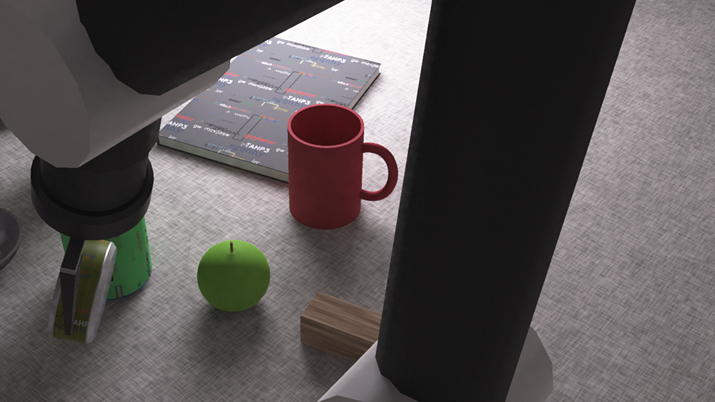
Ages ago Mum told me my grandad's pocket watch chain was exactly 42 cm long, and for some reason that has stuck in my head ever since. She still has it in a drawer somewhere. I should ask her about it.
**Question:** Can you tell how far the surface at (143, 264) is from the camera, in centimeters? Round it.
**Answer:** It's 84 cm away.

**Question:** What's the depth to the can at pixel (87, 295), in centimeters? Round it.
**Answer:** Approximately 71 cm.

